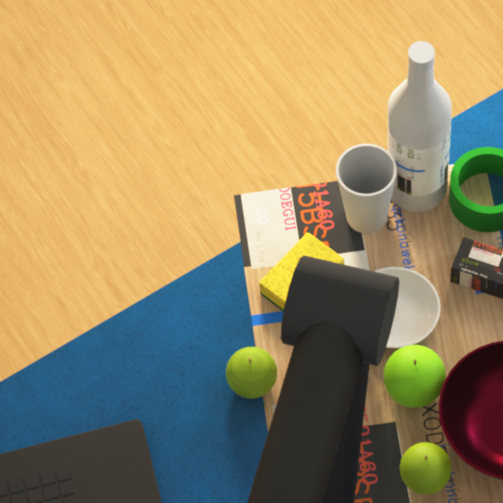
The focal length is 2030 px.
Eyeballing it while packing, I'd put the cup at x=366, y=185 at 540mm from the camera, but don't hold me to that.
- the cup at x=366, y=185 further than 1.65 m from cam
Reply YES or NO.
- YES
